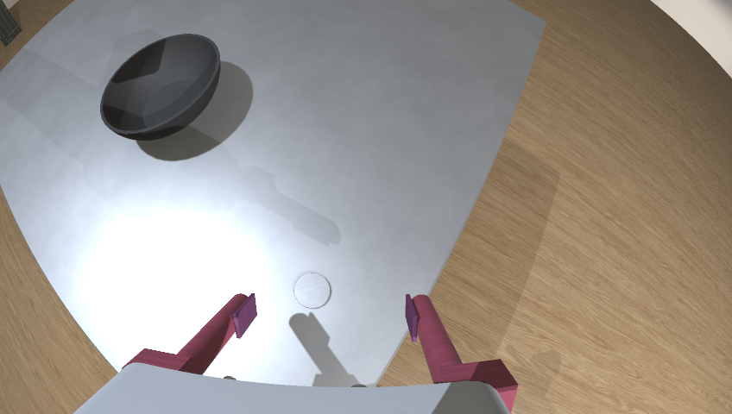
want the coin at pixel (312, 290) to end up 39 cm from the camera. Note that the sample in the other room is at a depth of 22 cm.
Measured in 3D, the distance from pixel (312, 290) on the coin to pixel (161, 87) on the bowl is 25 cm.
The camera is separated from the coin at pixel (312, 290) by 21 cm.
